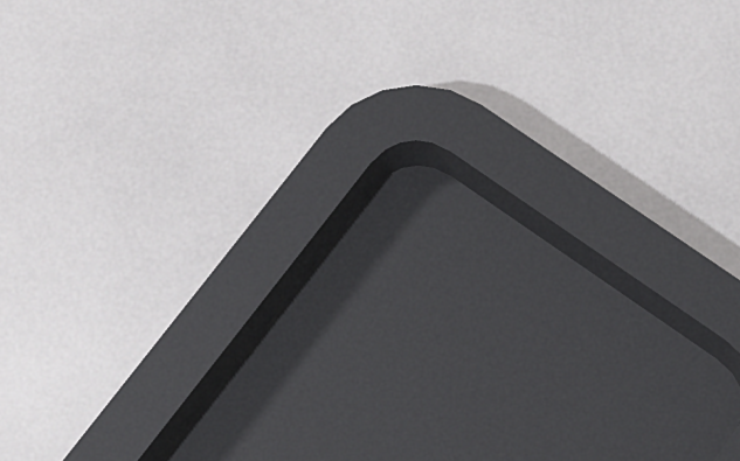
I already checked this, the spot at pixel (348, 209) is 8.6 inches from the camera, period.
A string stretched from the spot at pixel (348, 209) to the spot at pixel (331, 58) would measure 0.8 inches.
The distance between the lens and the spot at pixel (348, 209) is 8.6 inches.
